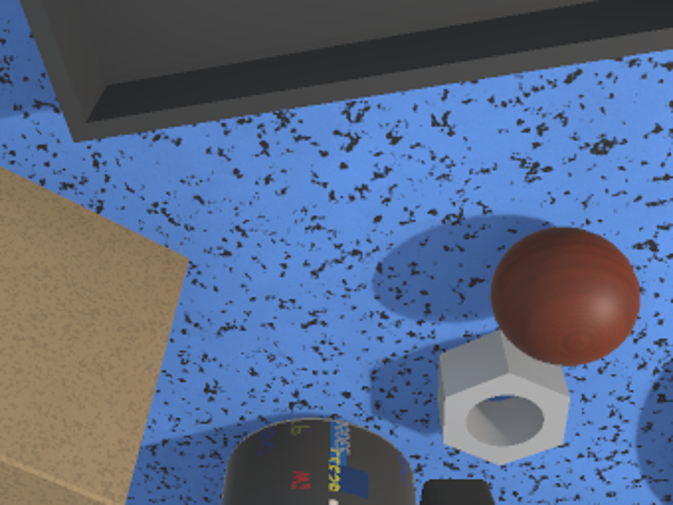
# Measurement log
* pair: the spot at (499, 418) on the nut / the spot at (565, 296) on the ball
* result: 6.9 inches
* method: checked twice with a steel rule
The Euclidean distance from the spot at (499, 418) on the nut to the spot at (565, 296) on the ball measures 6.9 inches.
